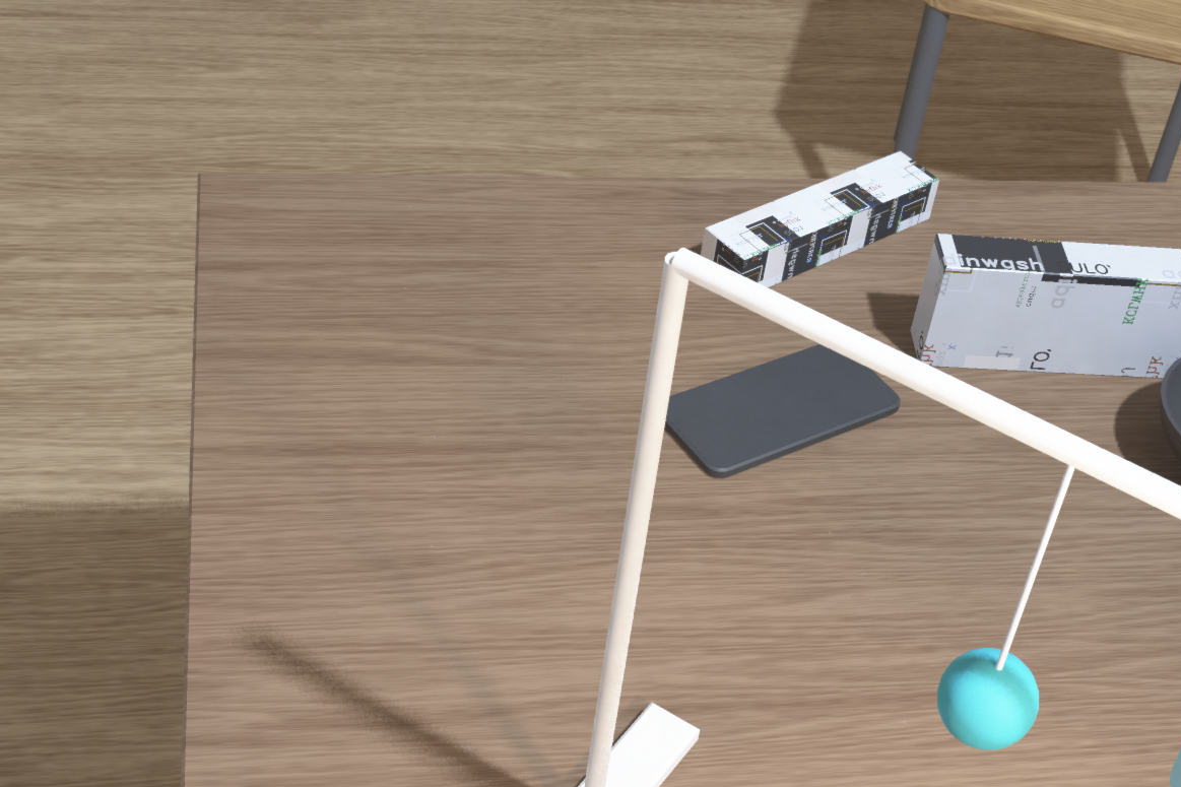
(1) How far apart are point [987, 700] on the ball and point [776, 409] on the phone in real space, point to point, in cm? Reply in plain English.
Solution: approx 47.8 centimeters
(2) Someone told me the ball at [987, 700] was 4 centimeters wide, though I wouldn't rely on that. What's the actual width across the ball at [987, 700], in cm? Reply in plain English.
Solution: Close to 3.9 centimeters.
